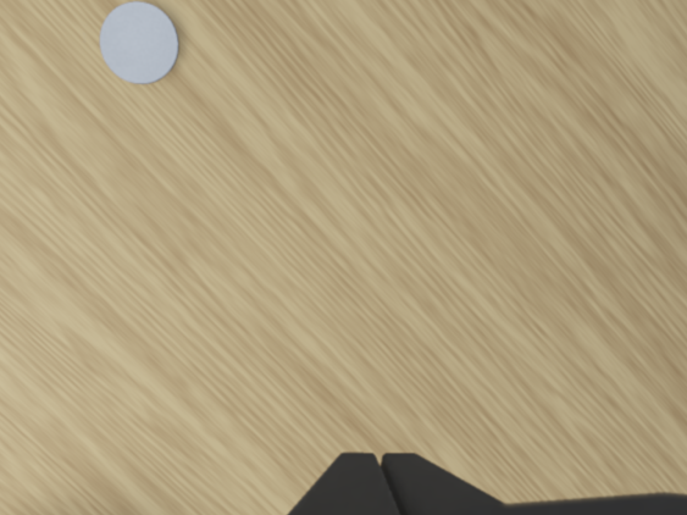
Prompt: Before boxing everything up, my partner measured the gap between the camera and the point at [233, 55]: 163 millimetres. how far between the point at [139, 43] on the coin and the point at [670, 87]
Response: roughly 148 millimetres

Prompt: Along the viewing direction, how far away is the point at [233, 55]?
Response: 163 millimetres

